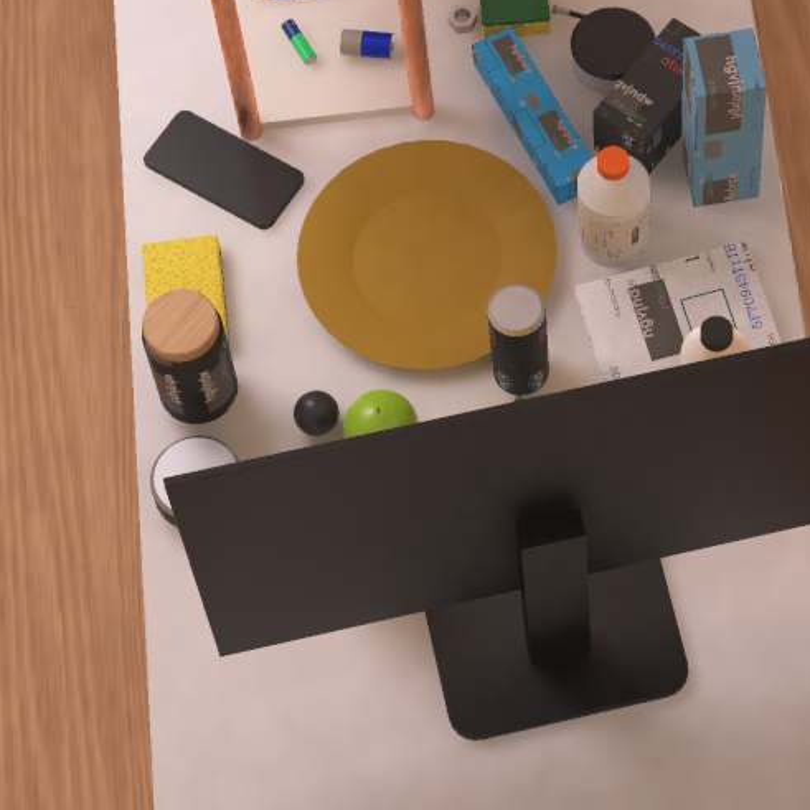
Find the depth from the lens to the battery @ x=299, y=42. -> Its depth is about 315 cm.
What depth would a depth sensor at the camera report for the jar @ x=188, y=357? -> That's 286 cm.
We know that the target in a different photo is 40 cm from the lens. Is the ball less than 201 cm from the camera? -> no
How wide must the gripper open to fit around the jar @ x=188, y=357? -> roughly 7 cm
